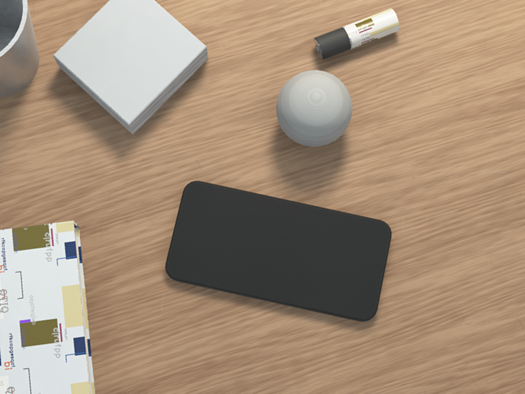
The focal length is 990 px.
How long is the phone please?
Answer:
0.159 metres
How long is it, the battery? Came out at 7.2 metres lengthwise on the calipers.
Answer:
Roughly 0.067 metres. The 7.2 metres figure must have the wrong number or unit.
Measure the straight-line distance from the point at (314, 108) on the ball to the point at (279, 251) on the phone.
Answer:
0.109 metres
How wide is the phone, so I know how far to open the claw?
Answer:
0.077 metres
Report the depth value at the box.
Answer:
0.748 metres
